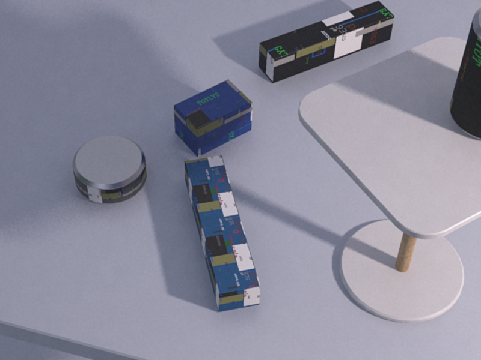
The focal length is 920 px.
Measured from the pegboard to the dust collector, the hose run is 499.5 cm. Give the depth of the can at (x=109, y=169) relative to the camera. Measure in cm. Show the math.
Physical size ≈ 8.3 cm
Endpoints: (74, 176), (145, 163)
Size in pixels = √((145 − 74)² + (176 − 163)²) = 72 px
Depth = focal length × physical size / size in pixels = 920 × 8.3 / 72 = 106.1 cm
